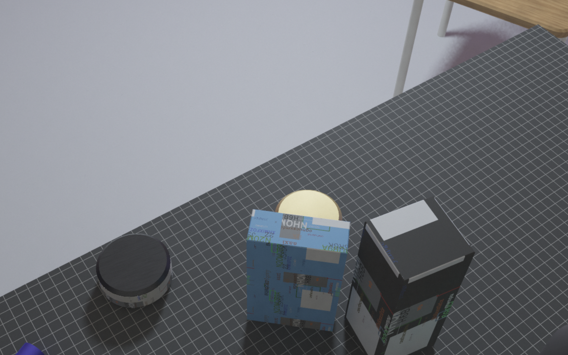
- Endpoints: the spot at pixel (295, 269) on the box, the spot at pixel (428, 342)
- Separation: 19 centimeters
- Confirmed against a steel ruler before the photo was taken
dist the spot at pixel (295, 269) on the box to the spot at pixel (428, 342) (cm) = 19
